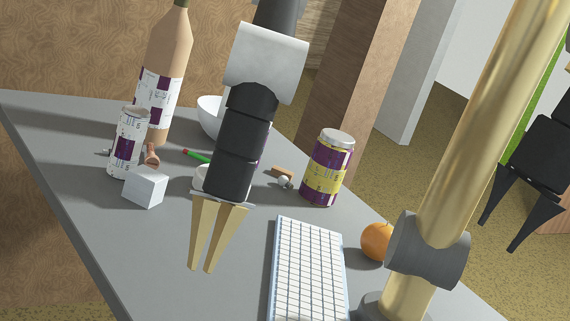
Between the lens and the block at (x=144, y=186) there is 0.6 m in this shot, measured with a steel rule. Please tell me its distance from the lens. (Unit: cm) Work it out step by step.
Distance from the camera = 60.0 cm (from the question)
So the depth is 60.0 cm.
